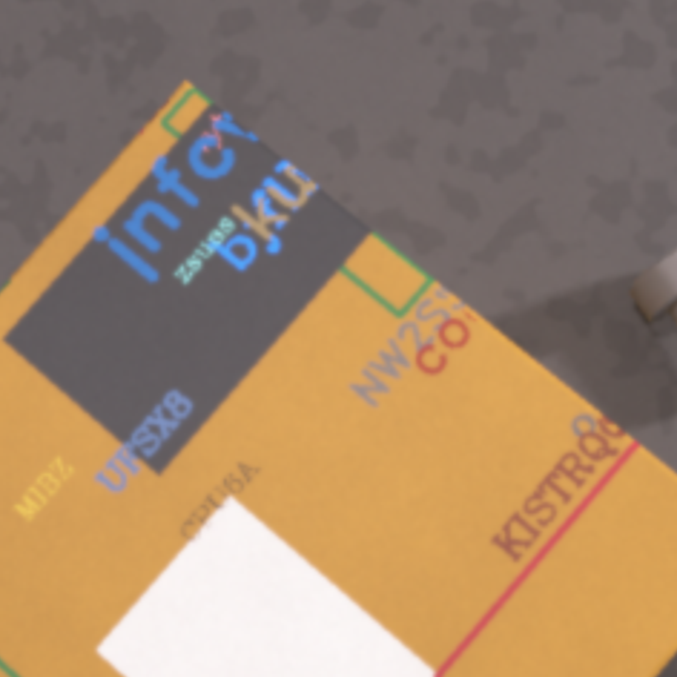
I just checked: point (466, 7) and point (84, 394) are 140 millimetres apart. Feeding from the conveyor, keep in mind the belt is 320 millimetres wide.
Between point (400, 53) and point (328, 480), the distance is 132 millimetres.
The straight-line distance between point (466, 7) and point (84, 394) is 140 millimetres.
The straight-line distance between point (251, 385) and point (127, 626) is 37 millimetres.
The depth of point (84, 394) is 197 millimetres.
